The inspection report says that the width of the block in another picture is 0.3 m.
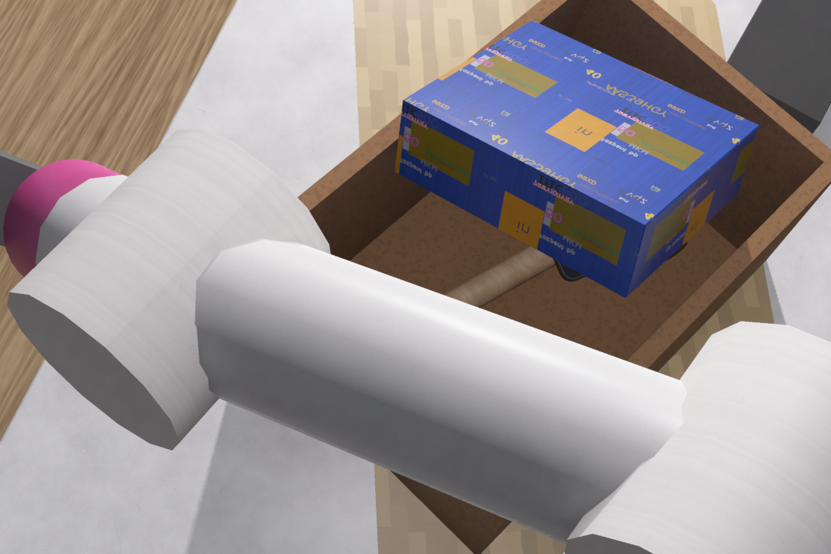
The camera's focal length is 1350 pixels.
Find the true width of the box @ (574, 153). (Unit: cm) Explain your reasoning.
Distance from the camera: about 97.3 cm
Opposite edges: (442, 75), (708, 220)
Span in pixels = sqrt((708 - 442)^2 + (220 - 75)^2) = 303 px
Actual span = distance from the camera * span in pixels / focal length = 97.3 * 303 / 1350 = 21.8 cm
